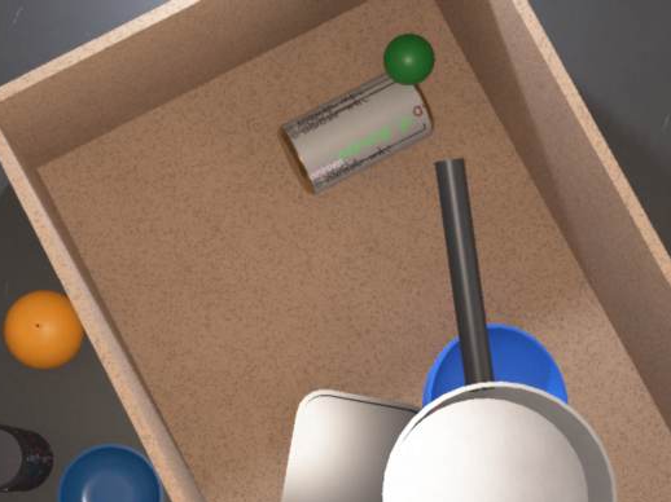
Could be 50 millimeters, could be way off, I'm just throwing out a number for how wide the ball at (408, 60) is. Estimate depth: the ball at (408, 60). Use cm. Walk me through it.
True size ≈ 4.1 cm
Endpoints: (384, 59), (434, 59)
Size in pixels = 434 − 384 = 50 px
Focal length ≈ 1520 px
Depth = focal length × true size ÷ size in pixels = 1520 × 4.1 ÷ 50 = 124.6 cm
